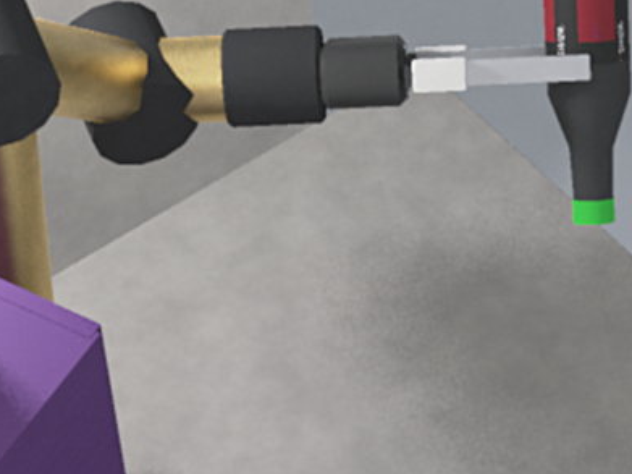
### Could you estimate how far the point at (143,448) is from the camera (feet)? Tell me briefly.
6.9 feet, roughly.

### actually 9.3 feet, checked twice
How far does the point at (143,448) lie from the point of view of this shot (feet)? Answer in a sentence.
That's given as 9.3 feet.

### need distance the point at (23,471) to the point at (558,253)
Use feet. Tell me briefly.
3.2 feet

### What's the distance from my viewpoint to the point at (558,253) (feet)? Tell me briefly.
9.8 feet.

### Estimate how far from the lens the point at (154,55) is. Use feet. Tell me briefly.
8.3 feet.

